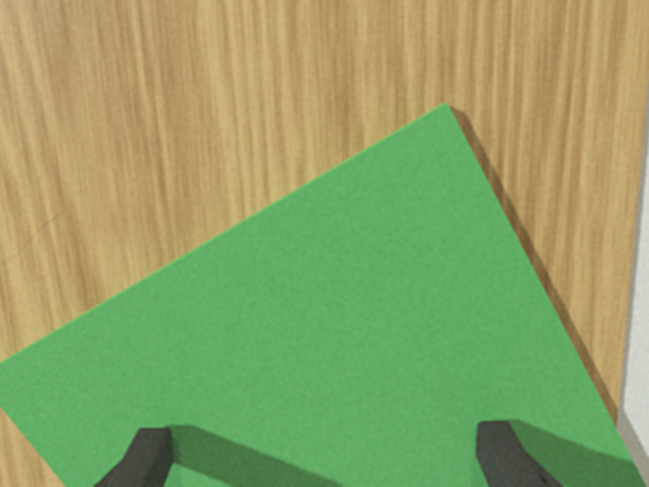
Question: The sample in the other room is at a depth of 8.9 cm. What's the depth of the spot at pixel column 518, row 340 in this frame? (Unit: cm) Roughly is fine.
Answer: 11 cm.

